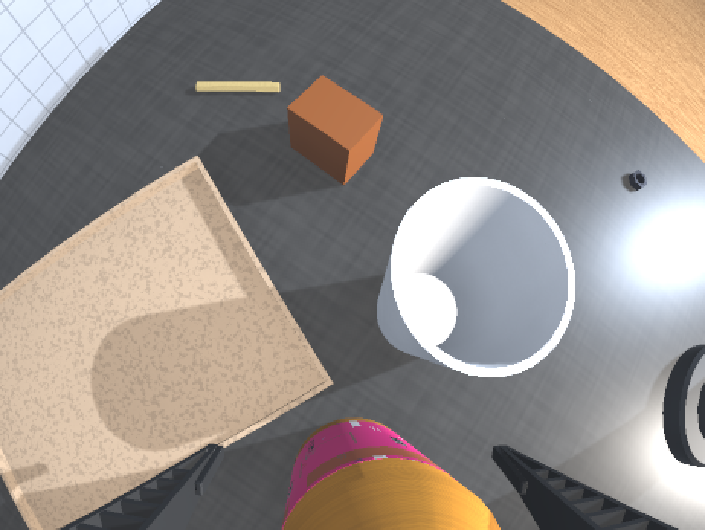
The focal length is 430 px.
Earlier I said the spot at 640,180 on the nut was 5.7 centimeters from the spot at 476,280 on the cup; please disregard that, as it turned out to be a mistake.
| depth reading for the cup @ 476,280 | 20.5 centimeters |
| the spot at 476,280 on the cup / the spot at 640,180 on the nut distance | 18.4 centimeters |
